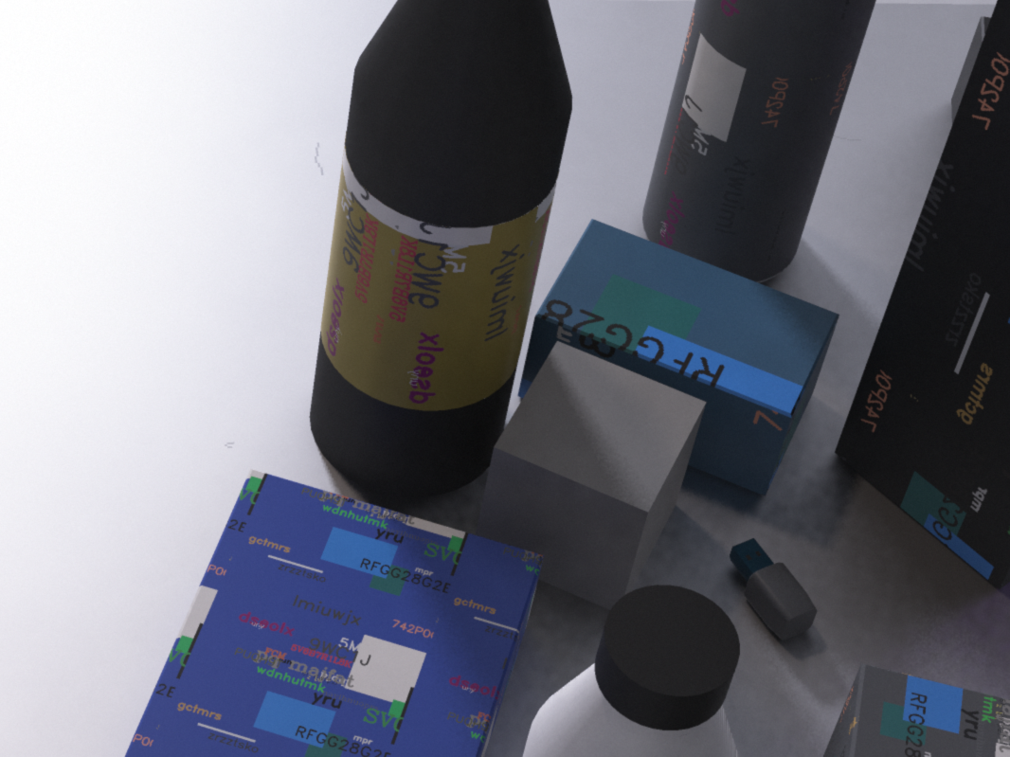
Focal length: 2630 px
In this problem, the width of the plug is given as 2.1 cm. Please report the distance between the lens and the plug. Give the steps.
Actual span = 2.1 cm (your figure)
Endpoints: (751, 602), (790, 572)
Apparent span = sqrt((790 - 751)^2 + (602 - 572)^2) = 49 px
Depth = focal length * actual span / apparent span = 2630 * 2.1 / 49 = 112.7 cm
